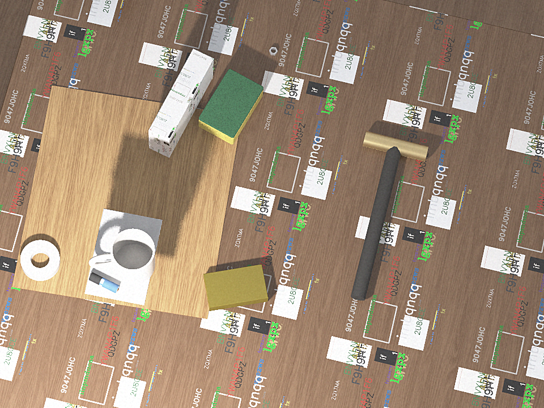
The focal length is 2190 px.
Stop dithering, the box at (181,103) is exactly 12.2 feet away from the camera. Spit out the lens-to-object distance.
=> It's 12.2 feet away.
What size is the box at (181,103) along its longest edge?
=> 0.6 feet end to end.
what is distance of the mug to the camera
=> Depth: 11.7 feet.
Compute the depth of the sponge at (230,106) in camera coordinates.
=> 12.4 feet.
